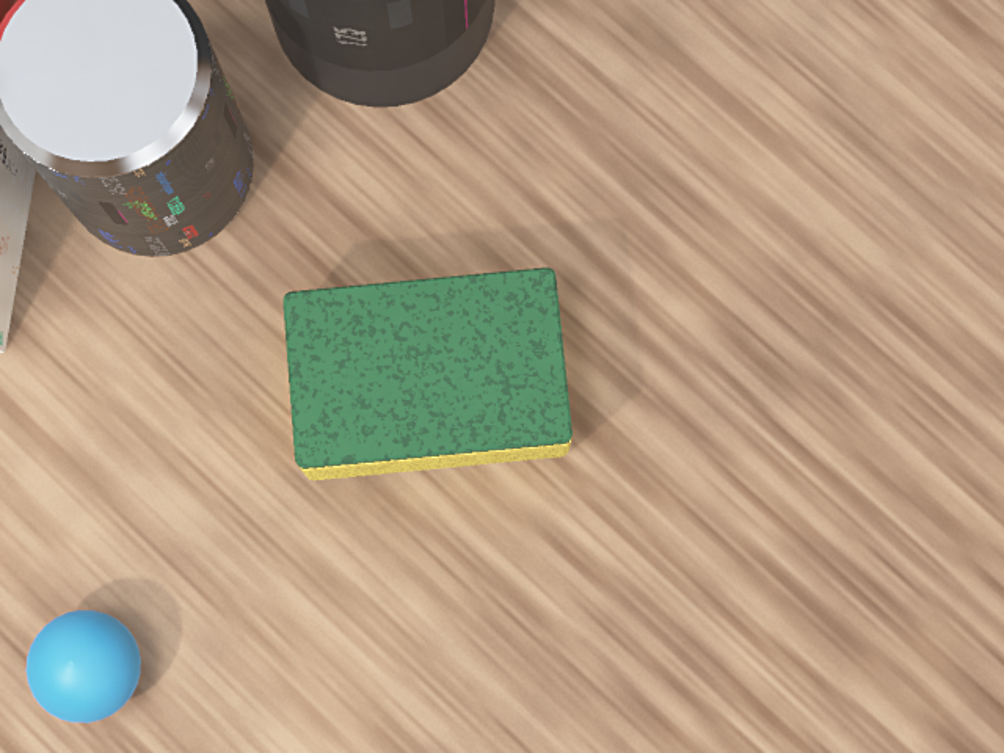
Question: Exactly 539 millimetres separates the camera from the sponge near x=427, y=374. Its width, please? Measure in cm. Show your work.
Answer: Depth = 53.9 cm, as given
Opposite edges: (417, 279), (435, 468)
Span in the image = sqrt((435 - 417)^2 + (468 - 279)^2) = 190 px
Focal length ≈ 1820 px
True span = depth * span in the image / focal length = 53.9 * 190 / 1820 = 5.6 cm
